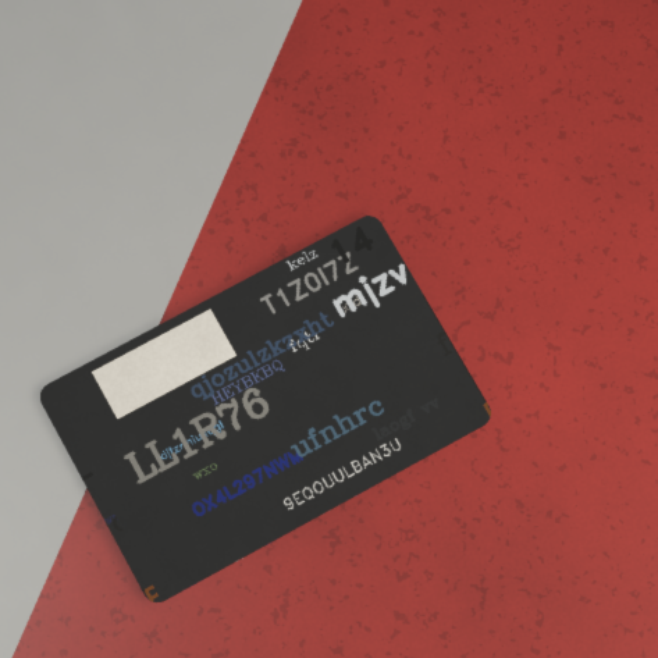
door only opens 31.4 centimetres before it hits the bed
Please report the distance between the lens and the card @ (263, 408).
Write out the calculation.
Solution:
Real span: about 5.4 cm
Edge pixels: (208, 299), (323, 512)
Apparent span = sqrt((323 - 208)^2 + (512 - 299)^2) = 242 px
Focal length: about 1960 px
Distance = focal length * real span / apparent span = 1960 * 5.4 / 242 = 43.7 cm
